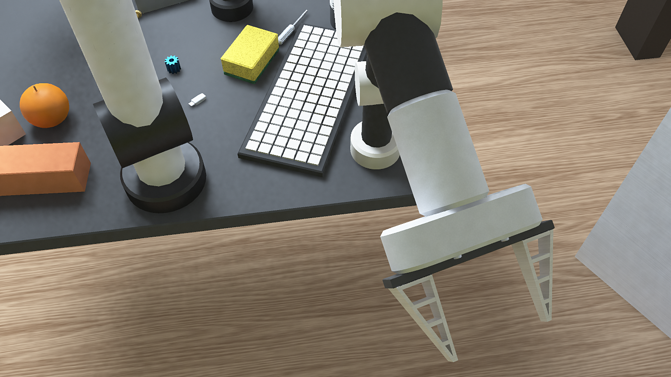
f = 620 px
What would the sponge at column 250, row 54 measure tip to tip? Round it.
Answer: approx. 0.1 m
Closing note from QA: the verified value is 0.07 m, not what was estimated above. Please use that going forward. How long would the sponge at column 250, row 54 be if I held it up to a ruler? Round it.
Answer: 0.07 m
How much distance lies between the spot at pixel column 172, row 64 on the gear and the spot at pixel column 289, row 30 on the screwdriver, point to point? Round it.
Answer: approx. 0.15 m
